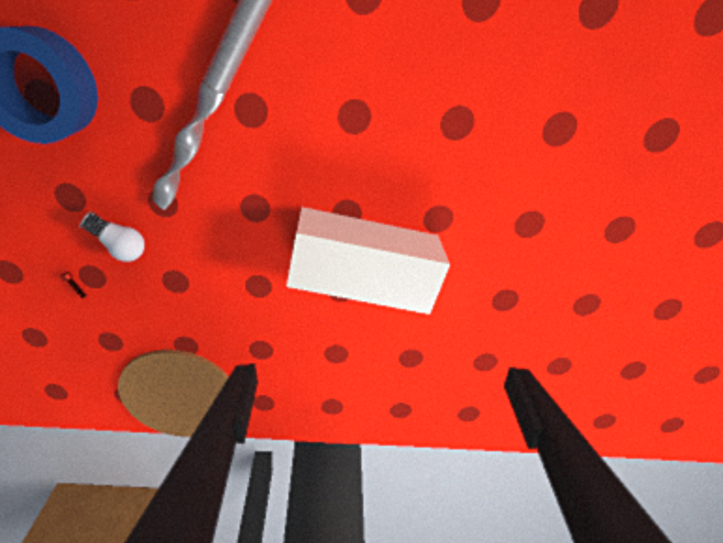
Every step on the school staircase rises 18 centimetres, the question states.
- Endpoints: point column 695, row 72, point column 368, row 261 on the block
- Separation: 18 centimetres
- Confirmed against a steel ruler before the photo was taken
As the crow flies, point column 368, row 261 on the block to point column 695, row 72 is 18 centimetres.
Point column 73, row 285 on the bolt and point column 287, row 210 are 15 centimetres apart.
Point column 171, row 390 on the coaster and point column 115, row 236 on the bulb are 13 centimetres apart.
